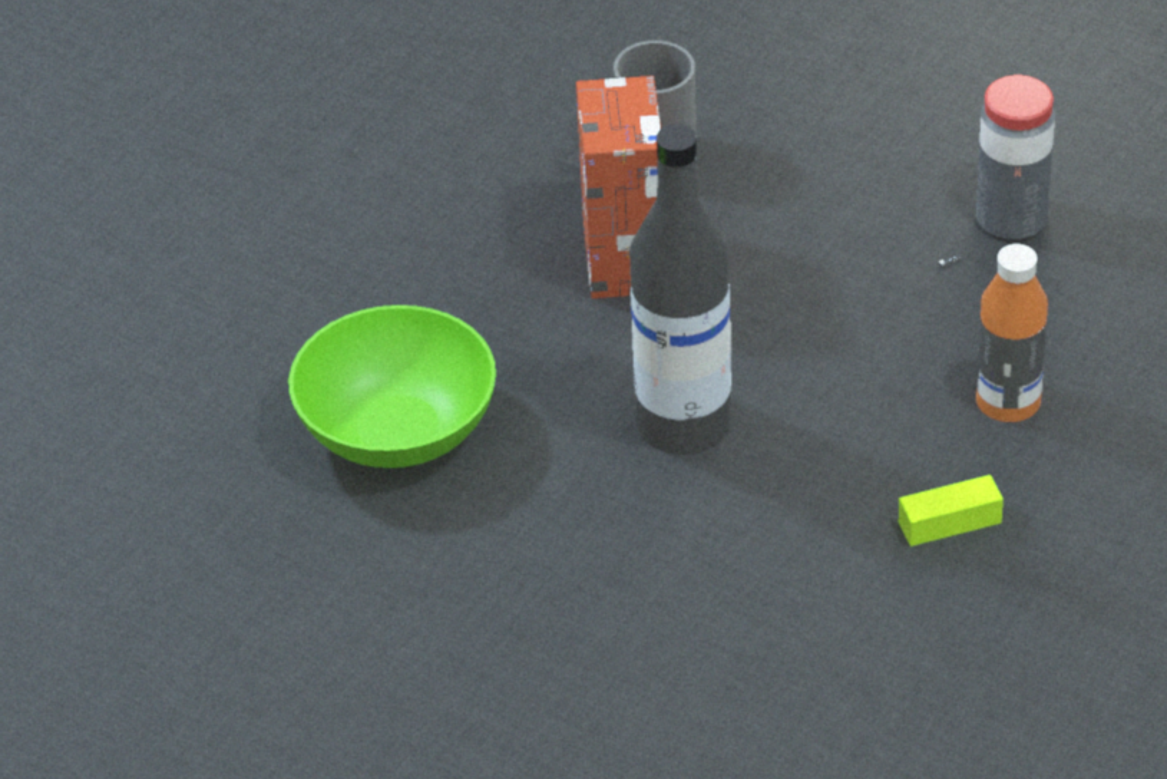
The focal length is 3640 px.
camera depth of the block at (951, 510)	2.82 m.
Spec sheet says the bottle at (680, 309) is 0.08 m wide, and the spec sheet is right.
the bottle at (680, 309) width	0.08 m.
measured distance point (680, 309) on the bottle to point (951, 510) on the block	0.28 m.
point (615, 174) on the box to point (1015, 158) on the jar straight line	0.36 m.
